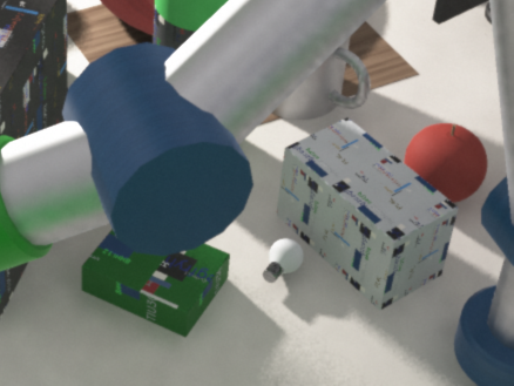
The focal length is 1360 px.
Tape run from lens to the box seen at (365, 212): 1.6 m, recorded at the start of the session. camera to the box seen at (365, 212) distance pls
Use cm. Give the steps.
Depth = 160.0 cm (given)
So the depth is 160.0 cm.
